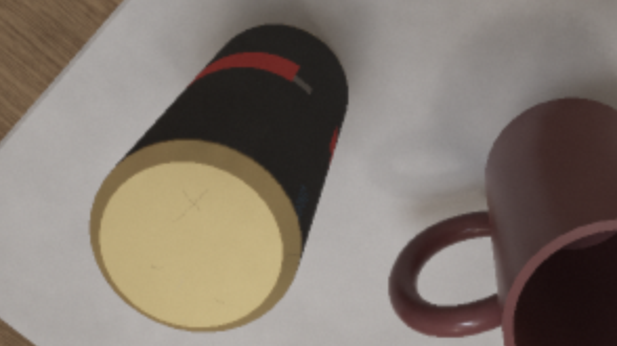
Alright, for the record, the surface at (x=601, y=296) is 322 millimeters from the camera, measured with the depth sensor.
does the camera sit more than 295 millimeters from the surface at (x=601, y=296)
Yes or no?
yes

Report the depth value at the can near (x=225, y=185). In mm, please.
In camera coordinates, the can near (x=225, y=185) has a depth of 224 millimeters.

